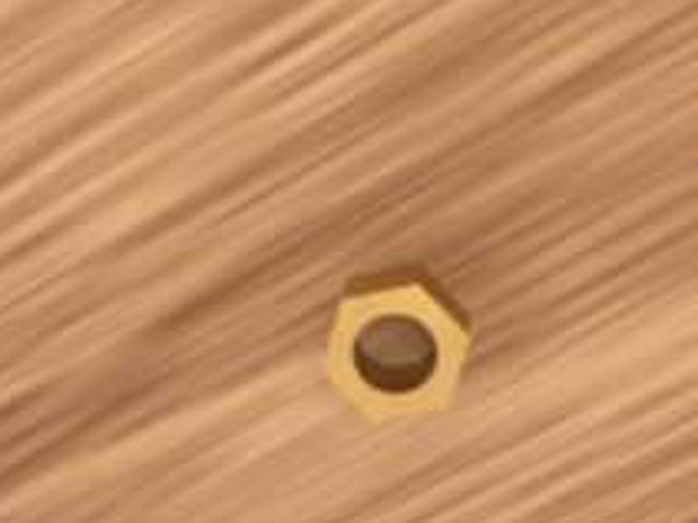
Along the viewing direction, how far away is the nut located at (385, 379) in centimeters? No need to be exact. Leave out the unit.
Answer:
36
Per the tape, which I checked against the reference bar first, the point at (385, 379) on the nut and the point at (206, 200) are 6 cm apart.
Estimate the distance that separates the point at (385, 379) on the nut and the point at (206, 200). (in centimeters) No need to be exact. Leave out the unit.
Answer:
6
